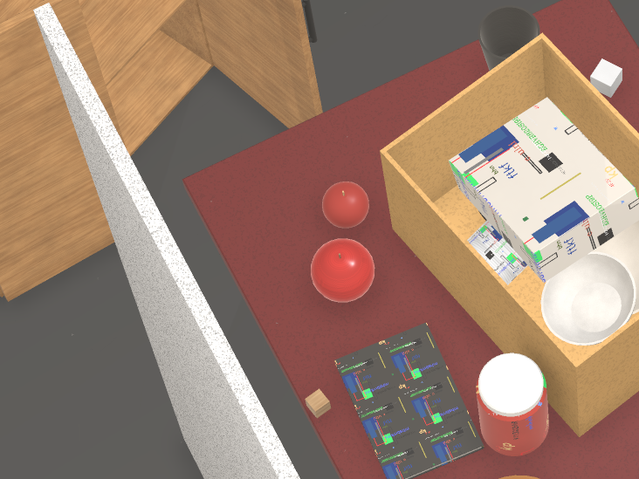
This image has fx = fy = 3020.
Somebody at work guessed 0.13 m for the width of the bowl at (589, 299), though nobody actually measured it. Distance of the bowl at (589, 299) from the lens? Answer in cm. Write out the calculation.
True span ≈ 12.1 cm
Endpoints: (549, 327), (630, 273)
Apparent span = sqrt((630 - 549)^2 + (327 - 273)^2) = 97 px
Depth = focal length * true span / apparent span = 3020 * 12.1 / 97 = 376.7 cm
